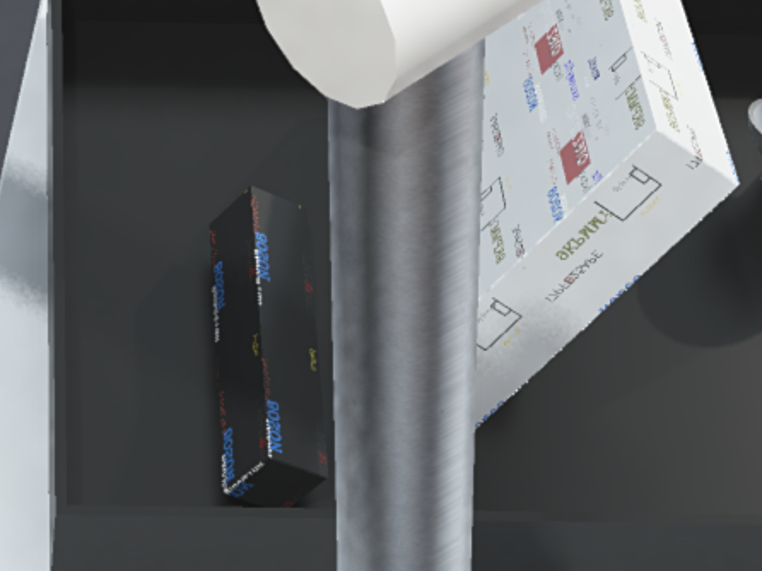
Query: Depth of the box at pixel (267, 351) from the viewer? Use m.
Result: 1.47 m
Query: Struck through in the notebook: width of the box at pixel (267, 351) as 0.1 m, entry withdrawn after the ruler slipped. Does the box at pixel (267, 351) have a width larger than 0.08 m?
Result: No
